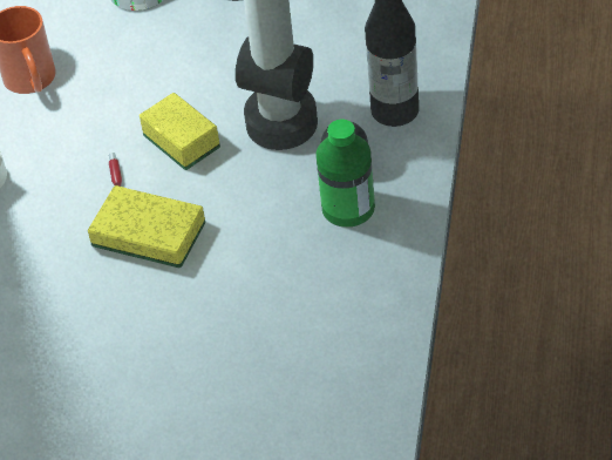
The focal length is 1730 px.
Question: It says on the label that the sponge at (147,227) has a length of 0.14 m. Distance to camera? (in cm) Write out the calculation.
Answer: True size = 14.0 cm, as given
Edge pixels: (98, 214), (195, 238)
Size in pixels = √((195 - 98)² + (238 - 214)²) = 100 px
Depth = focal length × true size / size in pixels = 1730 × 14.0 / 100 = 242.2 cm
